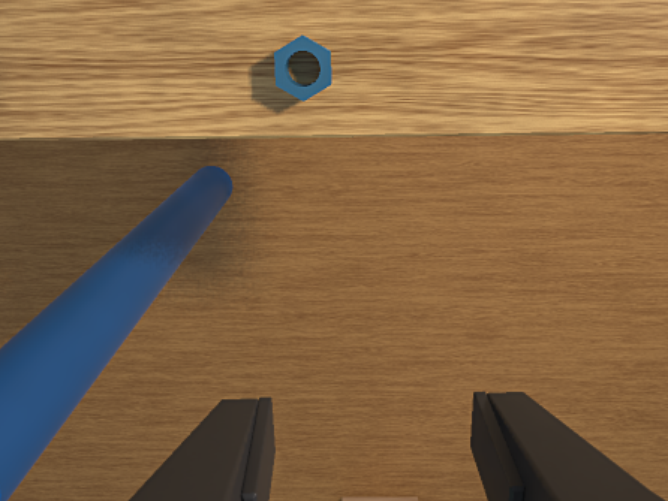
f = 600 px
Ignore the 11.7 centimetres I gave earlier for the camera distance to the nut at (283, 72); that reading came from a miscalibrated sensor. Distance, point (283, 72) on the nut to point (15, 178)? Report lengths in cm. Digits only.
119.6
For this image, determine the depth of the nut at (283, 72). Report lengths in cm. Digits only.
34.2
